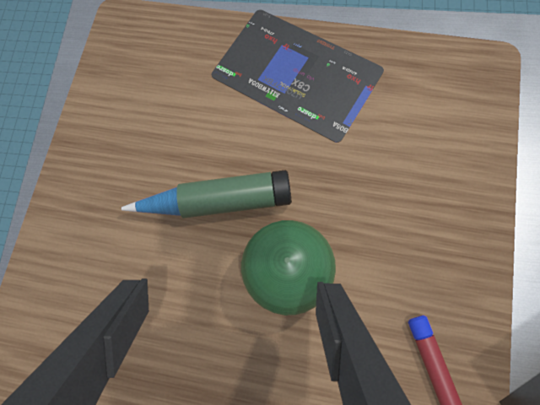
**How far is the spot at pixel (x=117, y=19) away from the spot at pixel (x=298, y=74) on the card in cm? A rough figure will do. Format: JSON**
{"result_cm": 12}

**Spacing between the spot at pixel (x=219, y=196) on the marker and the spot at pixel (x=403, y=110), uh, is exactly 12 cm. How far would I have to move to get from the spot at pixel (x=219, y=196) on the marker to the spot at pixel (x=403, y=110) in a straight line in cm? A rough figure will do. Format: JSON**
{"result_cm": 12}

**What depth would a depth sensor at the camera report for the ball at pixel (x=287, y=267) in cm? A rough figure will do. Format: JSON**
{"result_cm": 18}

